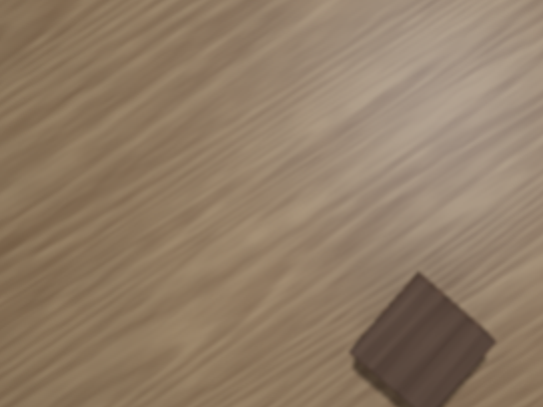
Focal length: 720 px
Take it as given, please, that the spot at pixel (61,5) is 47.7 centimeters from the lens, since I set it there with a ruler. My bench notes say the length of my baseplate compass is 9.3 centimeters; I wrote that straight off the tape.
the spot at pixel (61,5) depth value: 47.7 centimeters
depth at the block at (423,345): 36.5 centimeters
